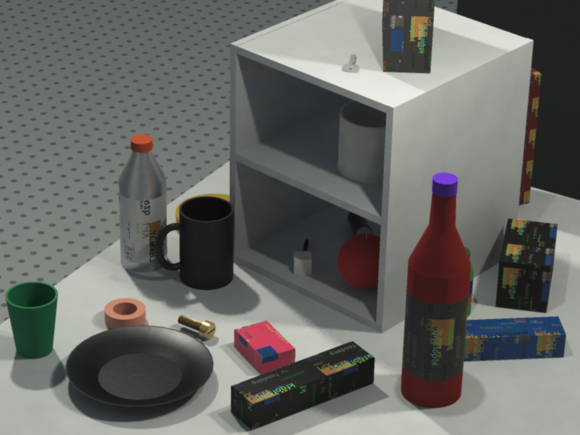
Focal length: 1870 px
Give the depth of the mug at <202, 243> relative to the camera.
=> Roughly 2.51 meters.
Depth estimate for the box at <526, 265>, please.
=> Roughly 2.49 meters.
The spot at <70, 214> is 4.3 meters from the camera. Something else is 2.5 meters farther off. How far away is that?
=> 6.8 meters.
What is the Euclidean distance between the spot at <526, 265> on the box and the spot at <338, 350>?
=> Roughly 0.3 meters.
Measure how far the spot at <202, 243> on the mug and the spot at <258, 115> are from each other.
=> Roughly 0.19 meters.
